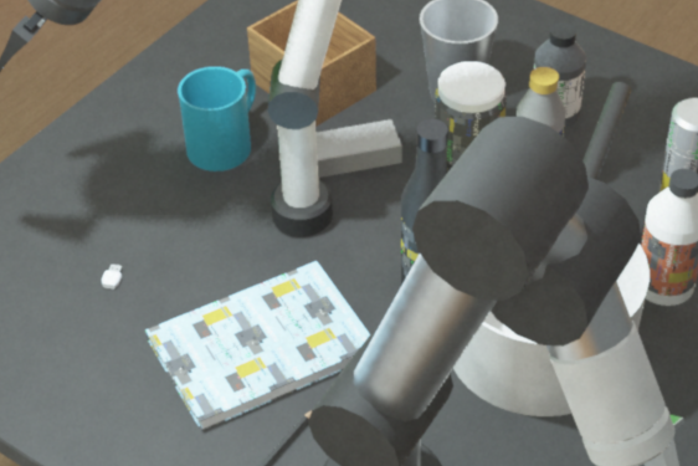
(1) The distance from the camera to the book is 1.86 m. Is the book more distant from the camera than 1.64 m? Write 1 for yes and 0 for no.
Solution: 1
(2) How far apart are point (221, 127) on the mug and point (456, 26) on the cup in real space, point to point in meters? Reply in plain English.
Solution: Going straight from point (221, 127) on the mug to point (456, 26) on the cup covers 0.38 m.
